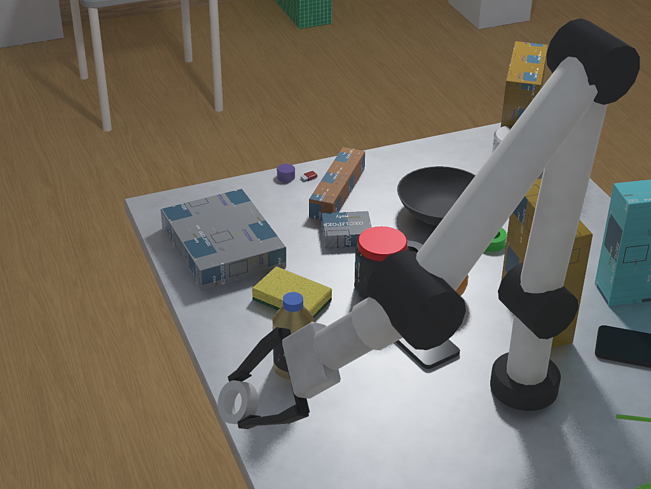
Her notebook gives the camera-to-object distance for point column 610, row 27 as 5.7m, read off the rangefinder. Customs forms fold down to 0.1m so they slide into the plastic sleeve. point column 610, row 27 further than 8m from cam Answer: No.
